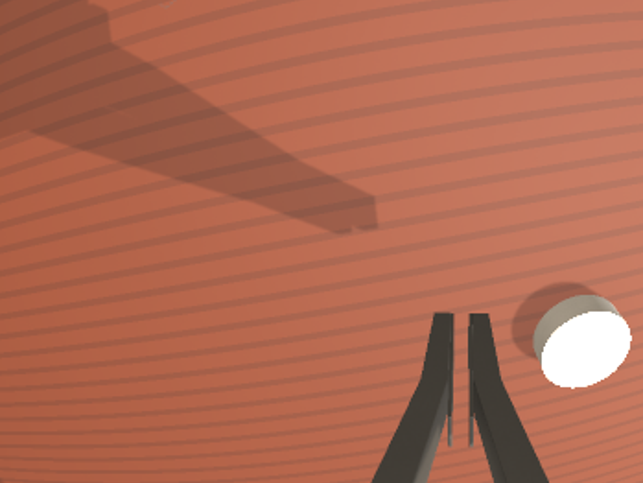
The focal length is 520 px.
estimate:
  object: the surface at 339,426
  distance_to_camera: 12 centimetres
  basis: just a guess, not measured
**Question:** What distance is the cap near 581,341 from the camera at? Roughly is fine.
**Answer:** 17 centimetres

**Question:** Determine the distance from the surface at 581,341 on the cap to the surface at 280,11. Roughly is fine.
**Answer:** 15 centimetres

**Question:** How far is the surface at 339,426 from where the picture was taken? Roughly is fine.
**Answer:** 21 centimetres

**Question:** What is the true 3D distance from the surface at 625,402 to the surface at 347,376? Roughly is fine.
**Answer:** 13 centimetres

